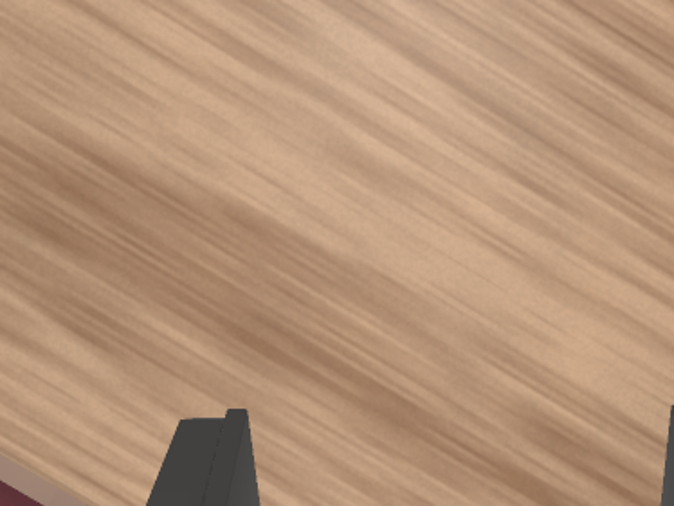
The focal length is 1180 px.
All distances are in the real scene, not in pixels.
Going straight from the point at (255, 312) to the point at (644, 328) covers 0.065m.
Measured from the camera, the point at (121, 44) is 0.196m away.
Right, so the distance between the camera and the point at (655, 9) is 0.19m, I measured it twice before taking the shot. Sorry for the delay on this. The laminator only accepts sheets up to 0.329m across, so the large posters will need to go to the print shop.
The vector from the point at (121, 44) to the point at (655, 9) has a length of 0.088m.
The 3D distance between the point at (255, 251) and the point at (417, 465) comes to 0.045m.
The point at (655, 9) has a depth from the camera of 0.19m.
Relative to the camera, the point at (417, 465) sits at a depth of 0.2m.
